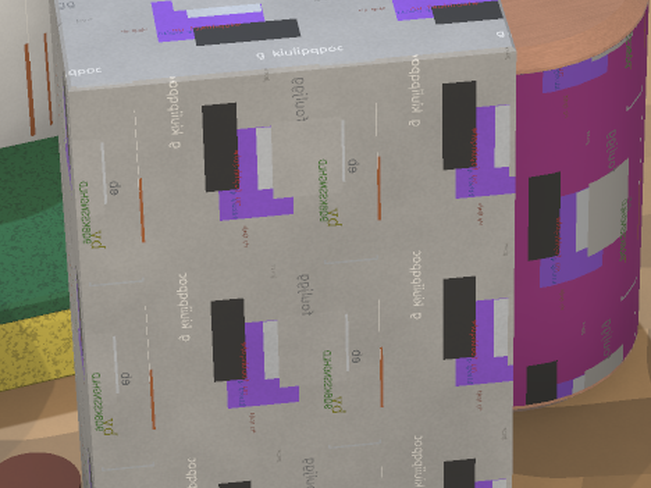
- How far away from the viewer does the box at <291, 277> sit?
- 914 mm.
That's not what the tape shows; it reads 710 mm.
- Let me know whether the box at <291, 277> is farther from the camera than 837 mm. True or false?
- False.
